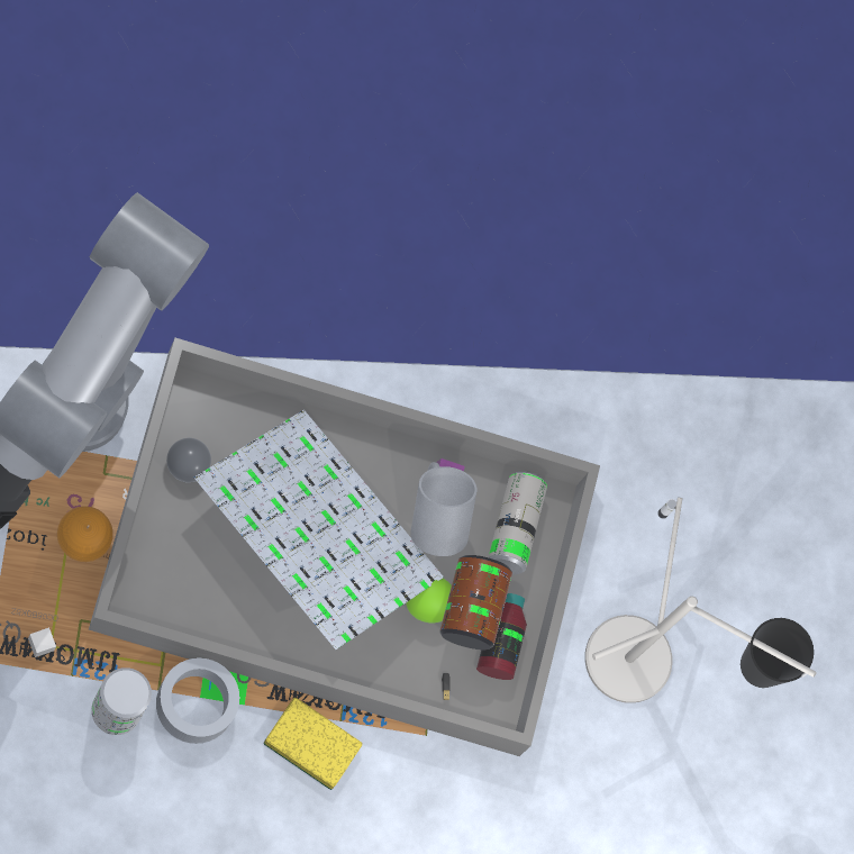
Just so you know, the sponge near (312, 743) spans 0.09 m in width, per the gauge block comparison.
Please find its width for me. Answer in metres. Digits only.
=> 0.09
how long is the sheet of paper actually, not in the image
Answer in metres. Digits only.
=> 0.36
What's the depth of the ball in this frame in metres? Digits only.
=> 6.25
